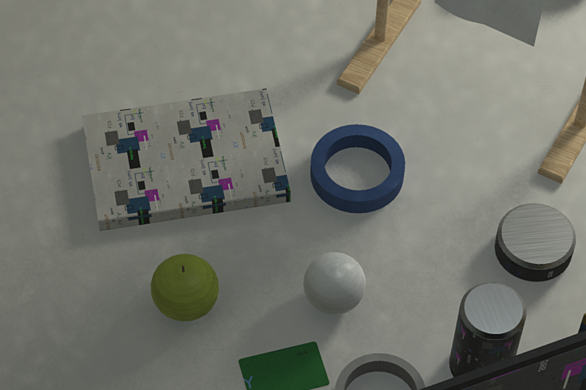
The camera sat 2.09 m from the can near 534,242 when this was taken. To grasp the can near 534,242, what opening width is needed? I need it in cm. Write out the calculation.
Distance from the camera ≈ 209.0 cm (from the question)
Edge pixels: (497, 231), (572, 253)
Span in the image = sqrt((572 - 497)^2 + (253 - 231)^2) = 78 px
Focal length ≈ 1630 px
Physical span = distance from the camera * span in the image / focal length = 209.0 * 78 / 1630 = 10.0 cm
